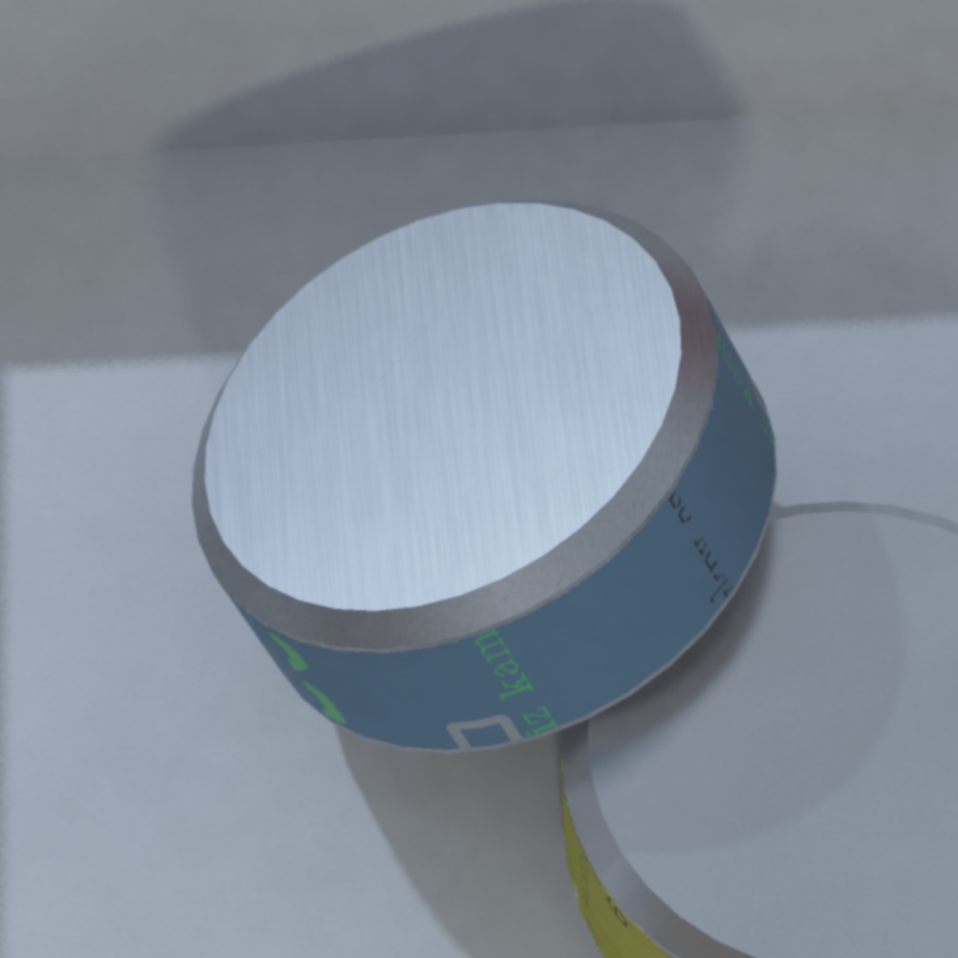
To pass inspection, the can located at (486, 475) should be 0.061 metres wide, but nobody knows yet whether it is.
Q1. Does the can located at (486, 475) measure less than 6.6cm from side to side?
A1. No.

